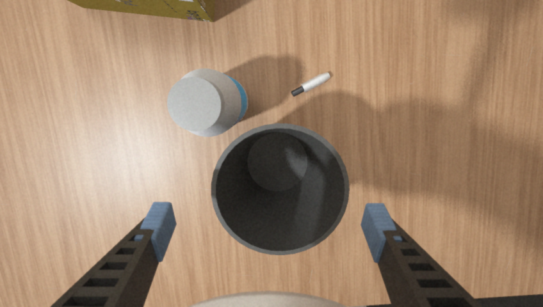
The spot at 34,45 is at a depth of 9.5 in.
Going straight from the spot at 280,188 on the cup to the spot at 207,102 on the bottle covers 5.2 in.
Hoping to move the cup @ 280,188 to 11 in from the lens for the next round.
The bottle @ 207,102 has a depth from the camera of 6.1 in.
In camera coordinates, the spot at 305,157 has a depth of 10.1 in.
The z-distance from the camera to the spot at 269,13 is 9.3 in.
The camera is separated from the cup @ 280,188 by 10.3 in.
